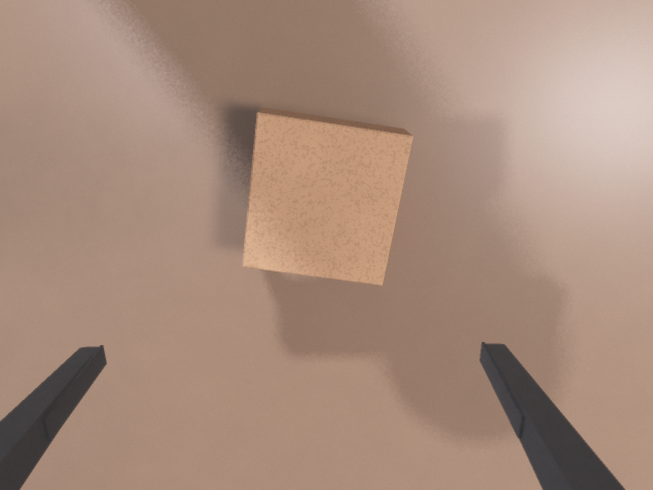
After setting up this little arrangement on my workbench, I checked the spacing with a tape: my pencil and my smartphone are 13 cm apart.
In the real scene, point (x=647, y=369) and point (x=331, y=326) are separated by 19.9 cm, point to point.
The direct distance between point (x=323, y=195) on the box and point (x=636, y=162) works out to 16.8 cm.
